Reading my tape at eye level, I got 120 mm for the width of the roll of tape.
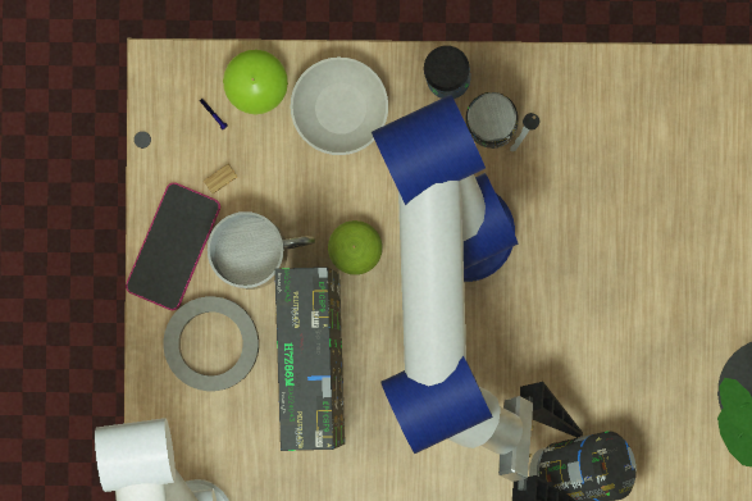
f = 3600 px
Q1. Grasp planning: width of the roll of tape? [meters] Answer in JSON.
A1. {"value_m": 0.12}

